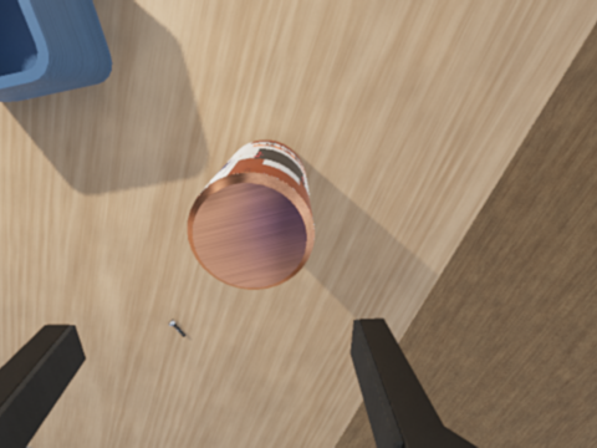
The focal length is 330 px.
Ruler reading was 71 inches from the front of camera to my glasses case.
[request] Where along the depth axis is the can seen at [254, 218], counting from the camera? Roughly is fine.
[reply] The can seen at [254, 218] has a depth from the camera of 6 inches.
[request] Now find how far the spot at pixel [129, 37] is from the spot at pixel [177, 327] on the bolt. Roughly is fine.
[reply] The spot at pixel [177, 327] on the bolt and the spot at pixel [129, 37] are 10 inches apart.
